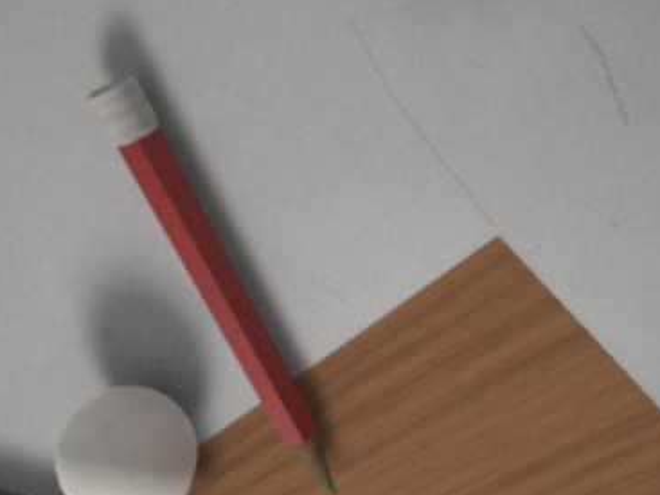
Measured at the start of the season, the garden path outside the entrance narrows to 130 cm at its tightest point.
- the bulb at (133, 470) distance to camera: 16.4 cm
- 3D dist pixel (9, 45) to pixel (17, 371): 10 cm
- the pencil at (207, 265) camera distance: 15.5 cm
